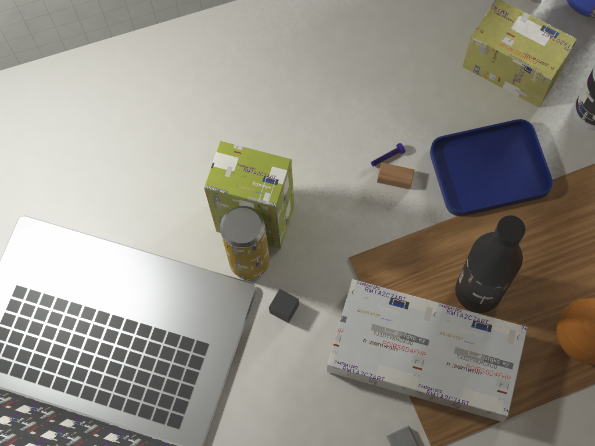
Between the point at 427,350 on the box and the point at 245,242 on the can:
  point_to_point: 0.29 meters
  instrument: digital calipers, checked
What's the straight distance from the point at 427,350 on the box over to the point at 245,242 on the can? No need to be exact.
0.29 meters
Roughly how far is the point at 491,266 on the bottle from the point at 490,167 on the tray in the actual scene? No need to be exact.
0.28 meters
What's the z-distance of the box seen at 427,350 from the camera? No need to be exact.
1.34 meters
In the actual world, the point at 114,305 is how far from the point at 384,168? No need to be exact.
0.44 meters
